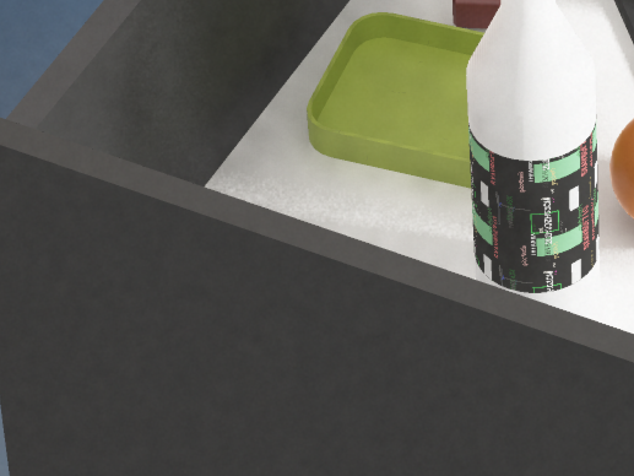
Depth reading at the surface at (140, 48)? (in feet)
approx. 11.3 ft
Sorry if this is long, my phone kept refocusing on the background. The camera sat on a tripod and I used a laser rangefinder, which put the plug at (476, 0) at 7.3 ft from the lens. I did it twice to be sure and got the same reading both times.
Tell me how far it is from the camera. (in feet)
7.3 ft
